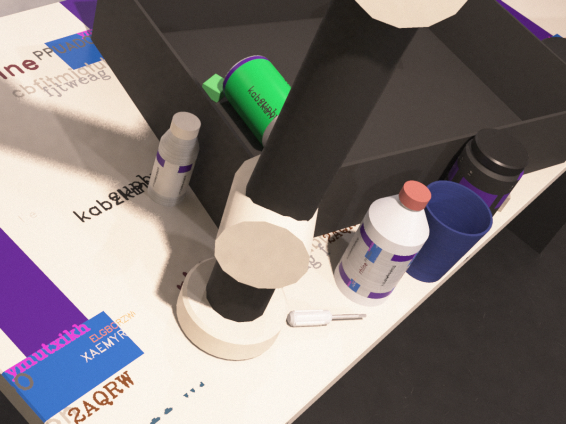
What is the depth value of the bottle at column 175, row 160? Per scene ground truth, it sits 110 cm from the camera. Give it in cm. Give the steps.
Distance from the camera: about 110.0 cm (your figure)
So the depth is 110.0 cm.
